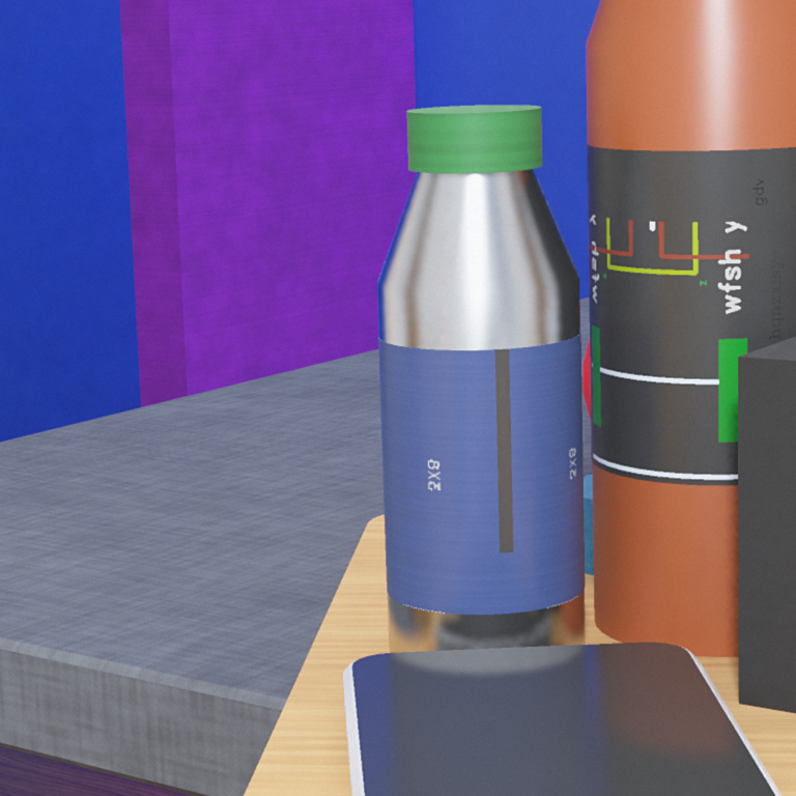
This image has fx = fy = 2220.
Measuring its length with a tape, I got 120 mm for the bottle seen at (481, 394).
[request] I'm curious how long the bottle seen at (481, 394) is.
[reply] The stated value is 120 mm.
